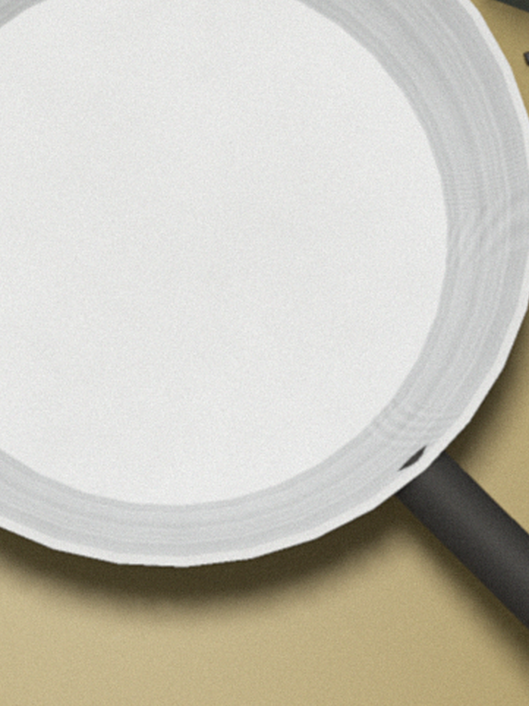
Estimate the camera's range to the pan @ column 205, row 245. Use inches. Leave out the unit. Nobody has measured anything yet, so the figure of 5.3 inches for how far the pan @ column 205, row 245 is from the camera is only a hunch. 42
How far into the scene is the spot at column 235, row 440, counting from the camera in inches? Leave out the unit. 41.4
